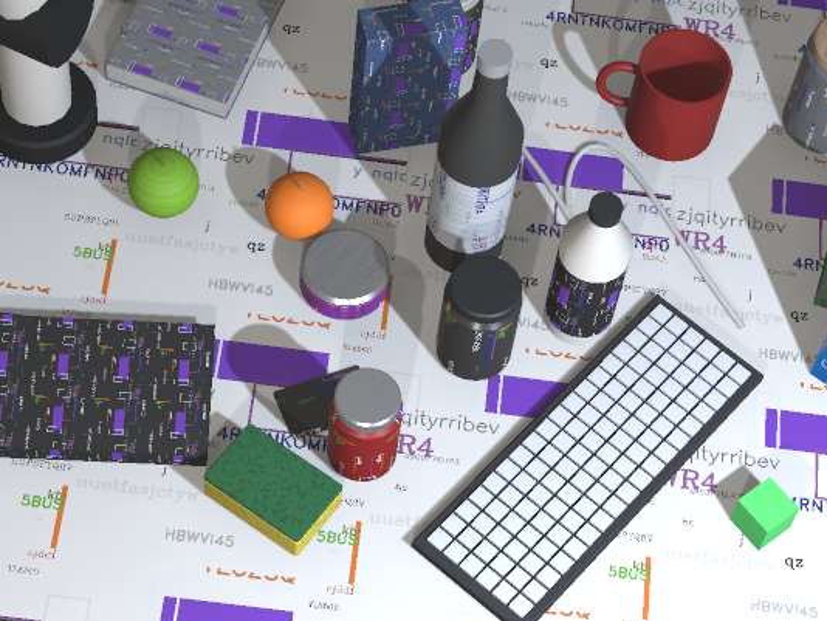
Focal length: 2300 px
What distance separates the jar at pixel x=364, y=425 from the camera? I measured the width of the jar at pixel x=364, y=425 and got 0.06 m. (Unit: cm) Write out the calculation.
Actual size ≈ 6.0 cm, as given
Edges: (329, 421), (400, 428)
Apparent size = √((400 − 329)² + (428 − 421)²) = 71 px
Depth = focal length × actual size ÷ apparent size = 2300 × 6.0 ÷ 71 = 194.4 cm
